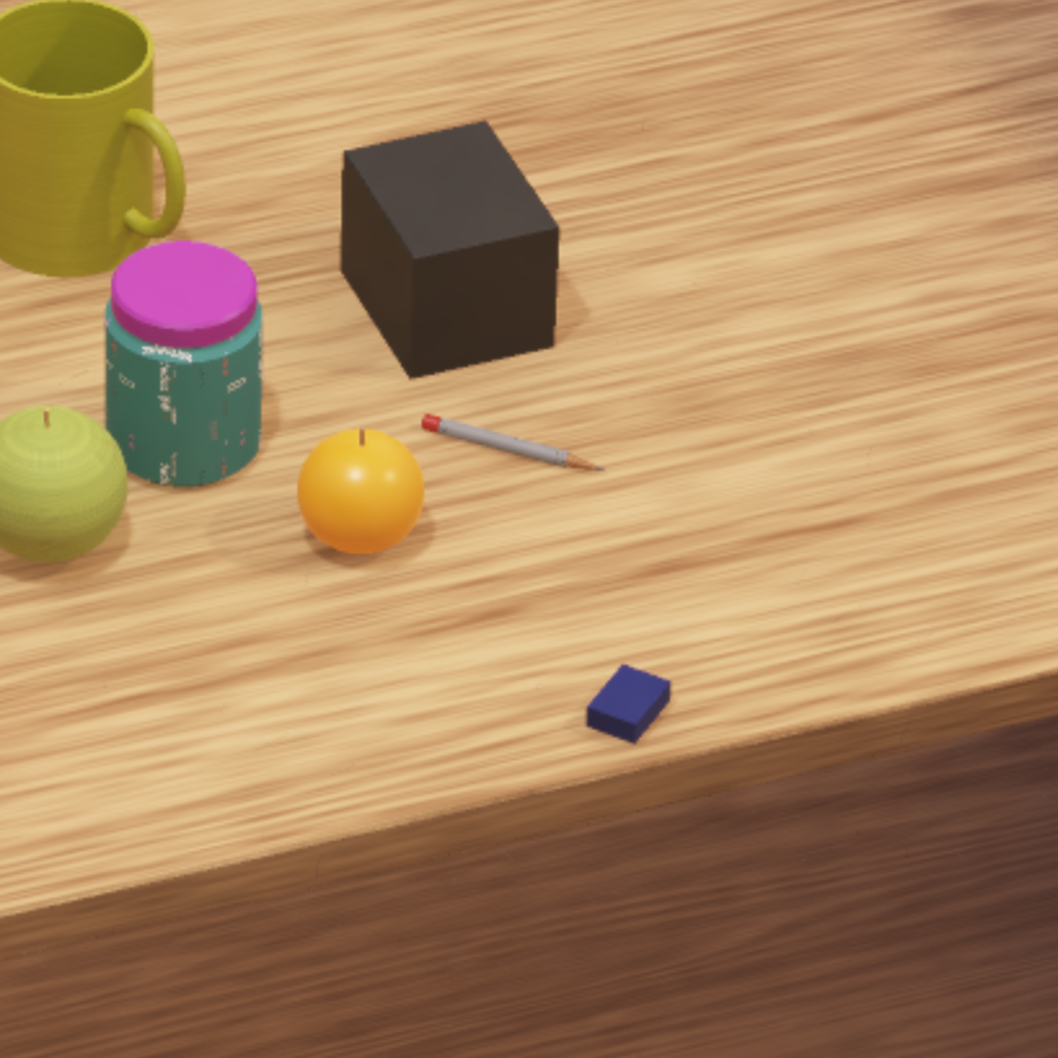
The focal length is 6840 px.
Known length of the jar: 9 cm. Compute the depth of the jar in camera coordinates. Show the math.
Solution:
True size = 9.0 cm, as given
Edges: (183, 241), (183, 485)
Size in the image = 485 - 241 = 244 px
Depth = focal length * true size / size in the image = 6840 * 9.0 / 244 = 252.3 cm
